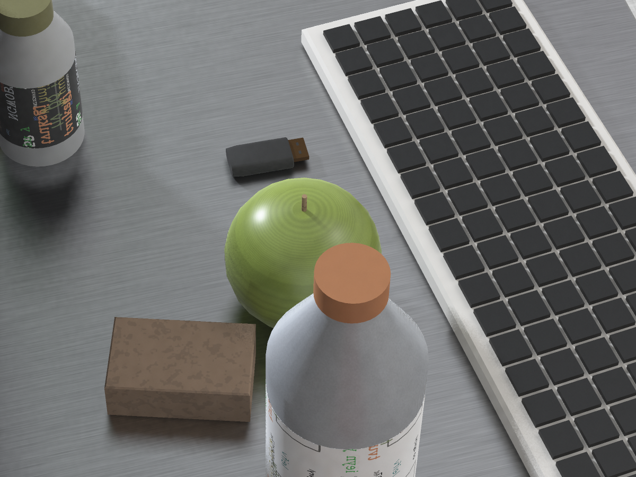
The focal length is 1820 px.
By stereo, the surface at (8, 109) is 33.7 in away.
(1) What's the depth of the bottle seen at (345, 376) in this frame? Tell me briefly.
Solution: It's 25.6 in away.
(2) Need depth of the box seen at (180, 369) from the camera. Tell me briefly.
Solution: It's 30.9 in away.
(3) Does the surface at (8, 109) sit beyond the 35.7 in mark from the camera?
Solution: Nope
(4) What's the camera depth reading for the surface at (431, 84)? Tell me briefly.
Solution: 35.6 in.
